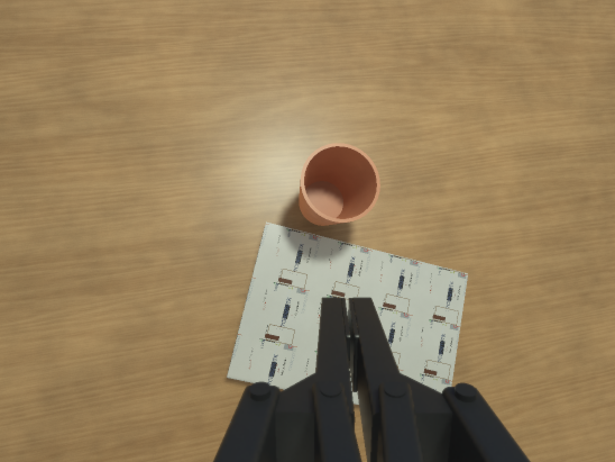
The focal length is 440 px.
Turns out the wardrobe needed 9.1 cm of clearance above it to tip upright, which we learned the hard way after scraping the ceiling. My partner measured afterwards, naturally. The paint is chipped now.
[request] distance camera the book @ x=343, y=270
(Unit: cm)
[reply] 43.9 cm.
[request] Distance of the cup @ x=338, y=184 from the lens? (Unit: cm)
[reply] 45.3 cm.
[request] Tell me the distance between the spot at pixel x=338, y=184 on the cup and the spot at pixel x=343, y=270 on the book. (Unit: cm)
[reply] 8.7 cm.
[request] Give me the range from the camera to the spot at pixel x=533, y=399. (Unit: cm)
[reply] 46.4 cm.
